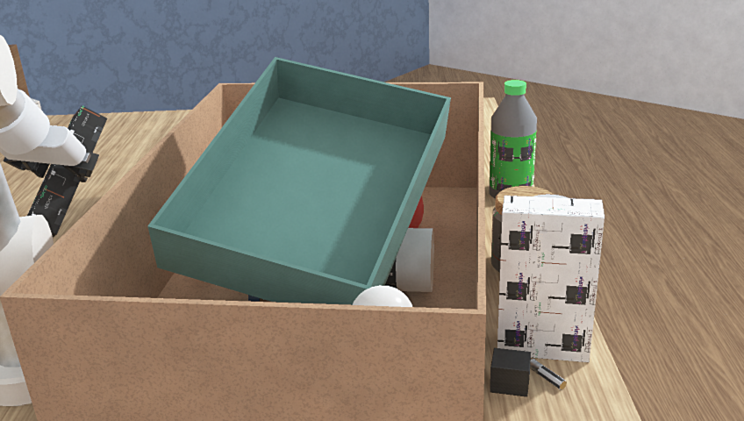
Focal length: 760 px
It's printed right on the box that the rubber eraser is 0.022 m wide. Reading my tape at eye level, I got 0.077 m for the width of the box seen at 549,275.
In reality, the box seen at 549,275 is 0.077 m wide.
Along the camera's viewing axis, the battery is 0.628 m out.
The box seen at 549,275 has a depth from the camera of 0.622 m.
